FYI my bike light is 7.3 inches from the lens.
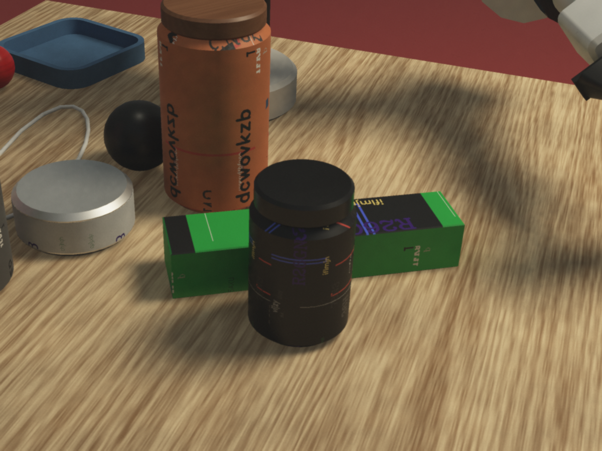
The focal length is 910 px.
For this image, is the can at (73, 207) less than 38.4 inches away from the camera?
Yes
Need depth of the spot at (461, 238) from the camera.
24.8 inches
